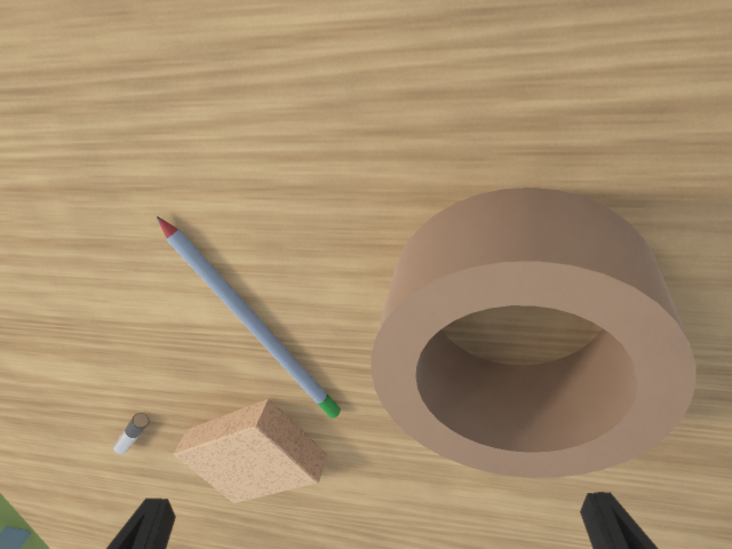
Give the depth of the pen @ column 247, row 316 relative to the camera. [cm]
25.5 cm
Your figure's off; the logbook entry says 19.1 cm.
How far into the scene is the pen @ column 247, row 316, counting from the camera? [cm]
19.1 cm
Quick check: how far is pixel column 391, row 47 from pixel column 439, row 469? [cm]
17.7 cm
